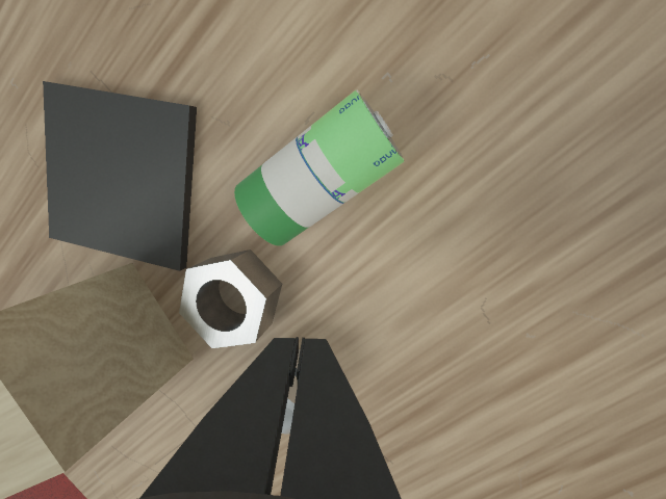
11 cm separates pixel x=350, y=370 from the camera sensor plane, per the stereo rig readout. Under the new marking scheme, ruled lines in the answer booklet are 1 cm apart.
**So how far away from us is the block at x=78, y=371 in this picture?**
9 cm

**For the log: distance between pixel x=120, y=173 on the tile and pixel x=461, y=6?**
10 cm

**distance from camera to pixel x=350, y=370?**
11 cm

